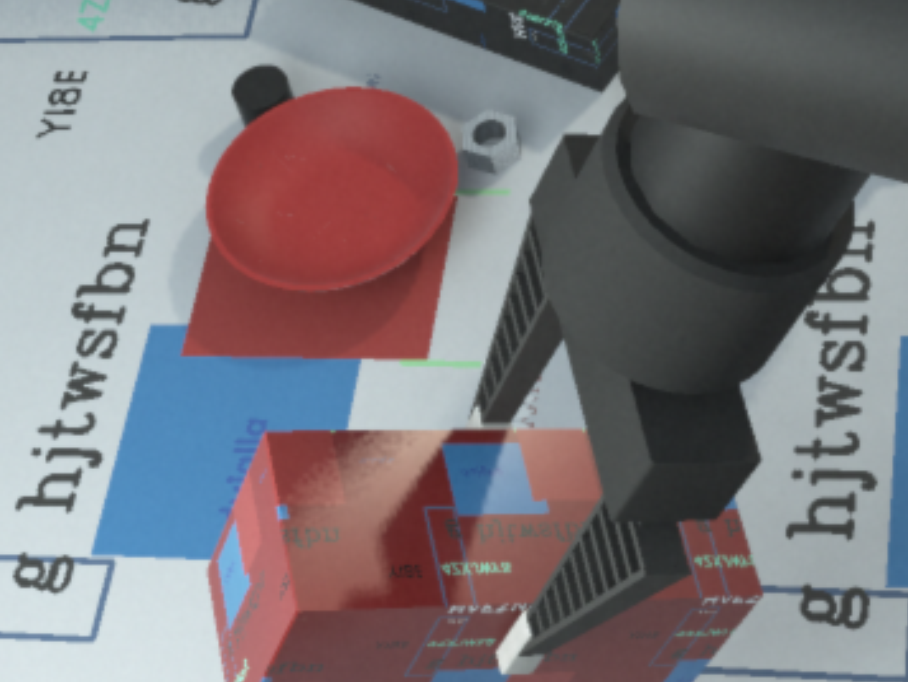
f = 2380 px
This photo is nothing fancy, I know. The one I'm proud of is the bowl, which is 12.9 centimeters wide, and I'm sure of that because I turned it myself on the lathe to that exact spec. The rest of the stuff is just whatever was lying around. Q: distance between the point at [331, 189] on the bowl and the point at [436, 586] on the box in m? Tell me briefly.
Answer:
I get 0.428 metres.
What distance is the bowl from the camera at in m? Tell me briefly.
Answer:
That's 1.215 metres.
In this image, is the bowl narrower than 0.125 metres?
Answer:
No.
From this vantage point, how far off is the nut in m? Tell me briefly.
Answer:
The camera is 1.193 metres from the nut.
